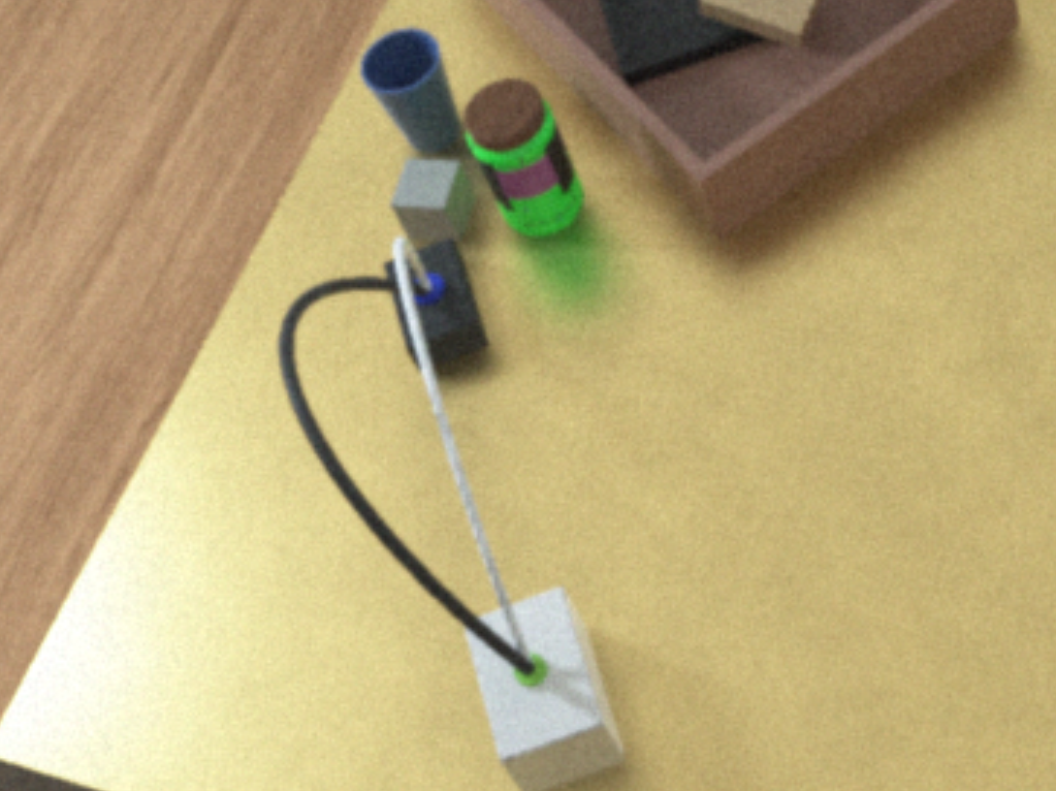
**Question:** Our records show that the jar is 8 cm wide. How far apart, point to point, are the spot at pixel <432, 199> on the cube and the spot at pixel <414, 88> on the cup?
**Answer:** 12 cm

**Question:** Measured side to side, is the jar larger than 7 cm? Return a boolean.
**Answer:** true

